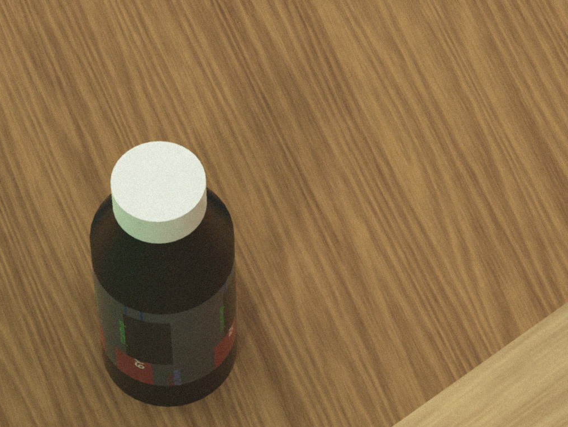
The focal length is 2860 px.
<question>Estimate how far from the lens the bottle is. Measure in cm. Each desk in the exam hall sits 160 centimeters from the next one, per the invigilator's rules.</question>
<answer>91</answer>
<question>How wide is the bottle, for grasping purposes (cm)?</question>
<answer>4.6</answer>
